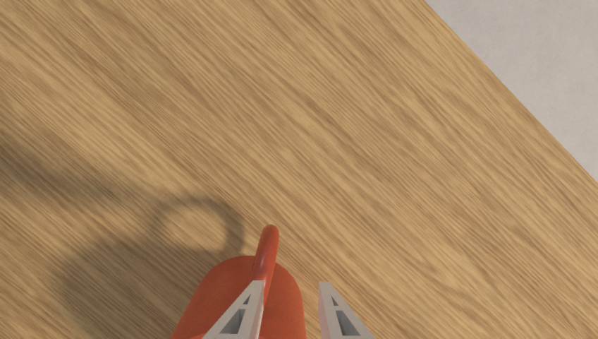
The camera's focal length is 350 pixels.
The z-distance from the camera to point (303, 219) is 0.245 m.
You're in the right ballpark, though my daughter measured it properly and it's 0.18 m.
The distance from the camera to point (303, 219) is 0.18 m.
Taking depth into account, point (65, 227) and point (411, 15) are 0.2 m apart.
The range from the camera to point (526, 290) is 0.19 m.
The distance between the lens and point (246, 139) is 0.174 m.
